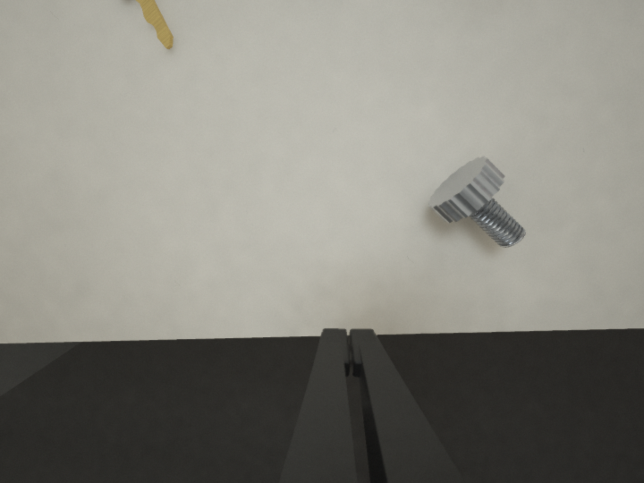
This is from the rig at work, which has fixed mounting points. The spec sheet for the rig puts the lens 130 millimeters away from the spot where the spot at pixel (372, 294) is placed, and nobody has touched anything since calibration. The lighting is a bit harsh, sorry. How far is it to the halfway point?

65 millimeters

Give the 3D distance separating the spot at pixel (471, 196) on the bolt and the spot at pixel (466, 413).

238 millimeters

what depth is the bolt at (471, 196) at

82 millimeters

